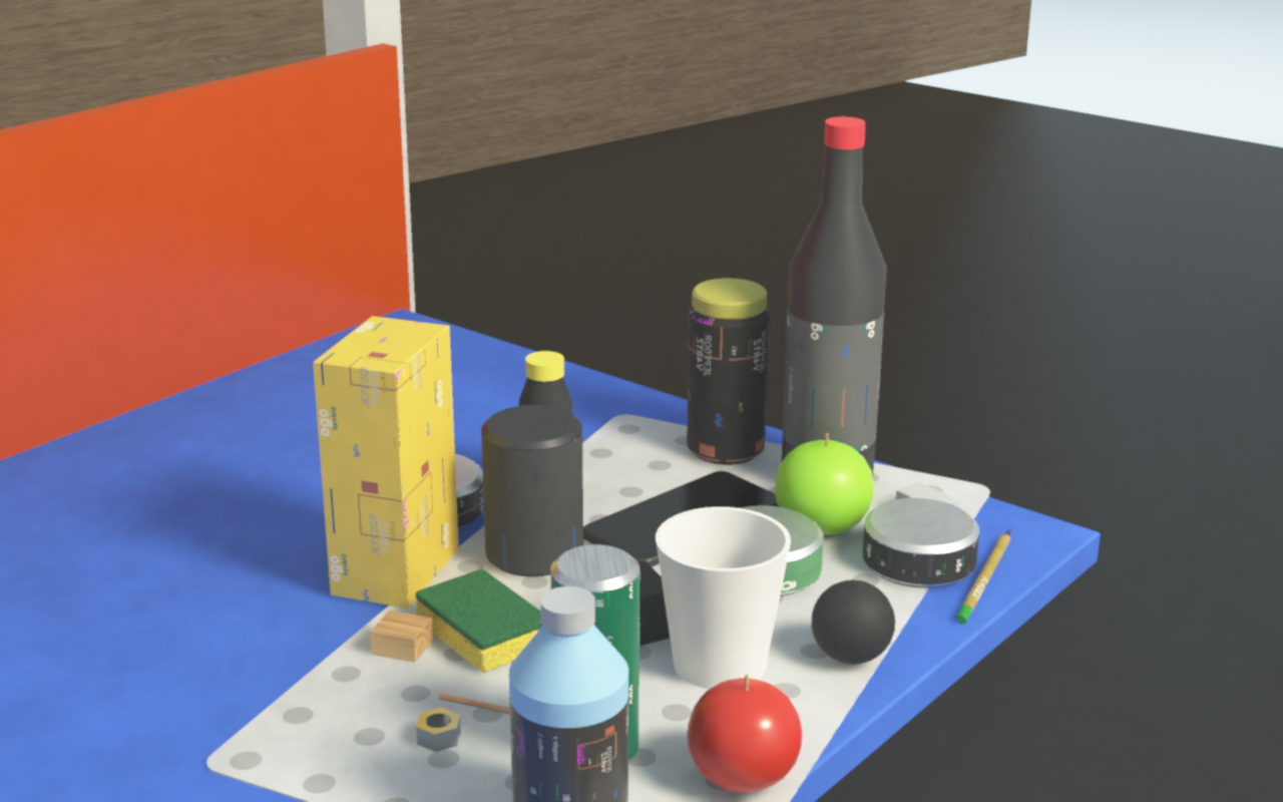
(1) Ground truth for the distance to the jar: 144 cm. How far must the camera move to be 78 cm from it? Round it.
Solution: 66 cm
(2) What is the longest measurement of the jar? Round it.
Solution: 15 cm
